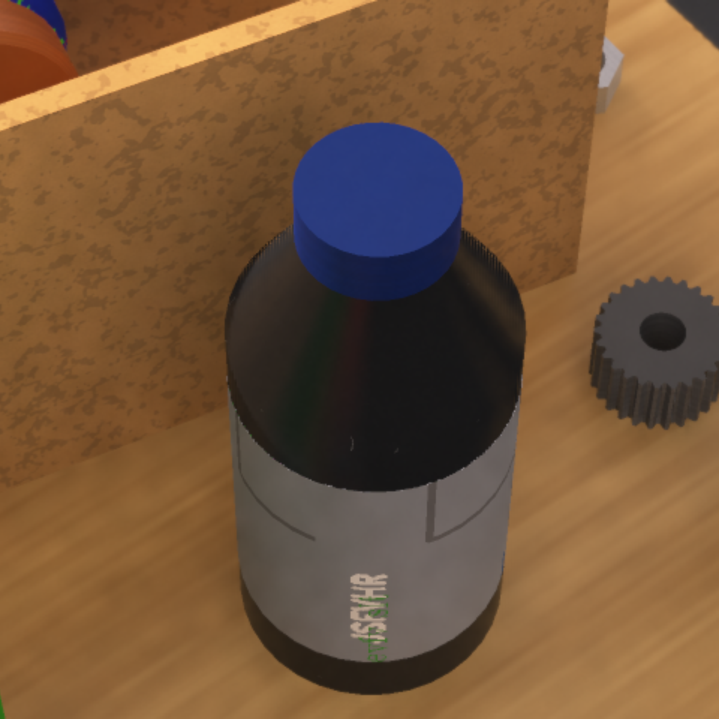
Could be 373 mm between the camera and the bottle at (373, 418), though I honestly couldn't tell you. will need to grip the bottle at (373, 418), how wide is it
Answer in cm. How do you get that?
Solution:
Distance ≈ 52.0 cm
Opposite edges: (229, 408), (519, 408)
Apparent size = 519 - 229 = 290 px
Focal length ≈ 2730 px
True size = distance · apparent size / focal length = 52.0 · 290 / 2730 = 5.5 cm
